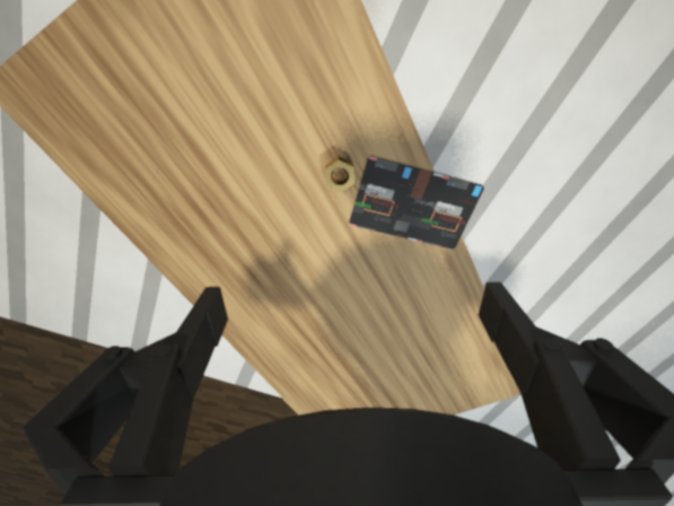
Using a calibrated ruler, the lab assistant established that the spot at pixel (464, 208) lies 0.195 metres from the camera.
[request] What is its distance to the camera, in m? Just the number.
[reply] 0.195
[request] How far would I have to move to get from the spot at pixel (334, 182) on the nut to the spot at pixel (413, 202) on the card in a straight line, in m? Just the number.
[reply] 0.046
